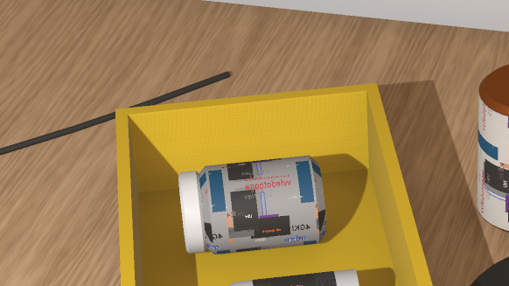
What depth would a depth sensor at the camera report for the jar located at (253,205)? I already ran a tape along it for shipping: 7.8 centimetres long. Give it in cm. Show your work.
Real span = 7.8 cm (from the question)
Opposite edges: (182, 213), (324, 198)
Span in the image = √((324 − 182)² + (213 − 198)²) = 143 px
Focal length ≈ 1620 px
Distance = focal length × real span / span in the image = 1620 × 7.8 / 143 = 88.4 cm
